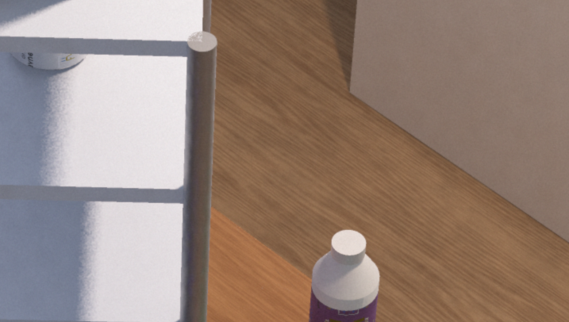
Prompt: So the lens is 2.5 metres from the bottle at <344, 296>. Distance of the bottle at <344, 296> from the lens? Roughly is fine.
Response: 2.5 metres

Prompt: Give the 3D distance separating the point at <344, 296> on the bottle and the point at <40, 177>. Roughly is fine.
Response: Approx. 0.5 metres

